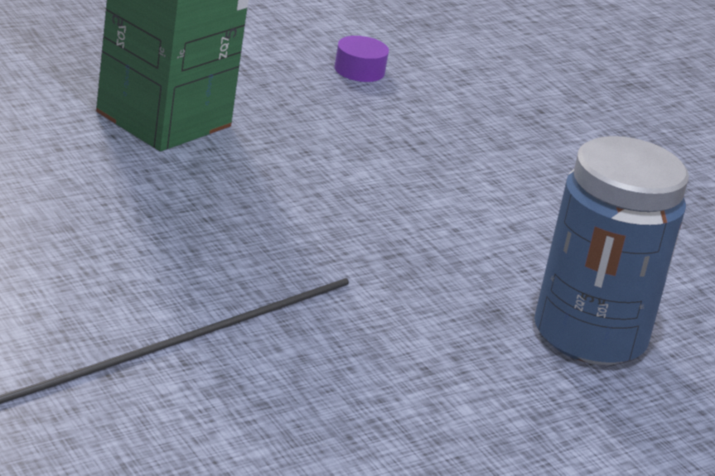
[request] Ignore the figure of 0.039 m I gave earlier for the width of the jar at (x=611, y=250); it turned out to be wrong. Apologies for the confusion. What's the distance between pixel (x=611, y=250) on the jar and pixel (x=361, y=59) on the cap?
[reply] About 0.357 m.
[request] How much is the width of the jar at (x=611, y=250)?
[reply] Somewhere near 0.066 m.
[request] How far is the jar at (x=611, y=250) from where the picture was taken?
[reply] The jar at (x=611, y=250) sits about 0.996 m away.
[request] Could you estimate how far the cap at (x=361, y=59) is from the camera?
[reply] Close to 1.312 m.
